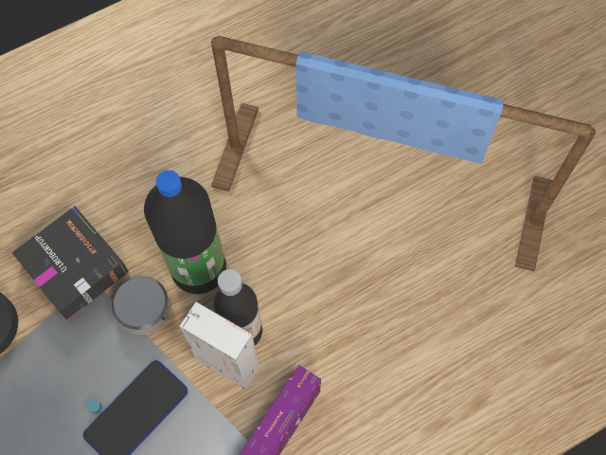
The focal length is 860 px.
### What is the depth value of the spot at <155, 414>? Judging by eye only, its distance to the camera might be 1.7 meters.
1.255 meters

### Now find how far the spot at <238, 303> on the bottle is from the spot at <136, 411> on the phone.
0.255 meters

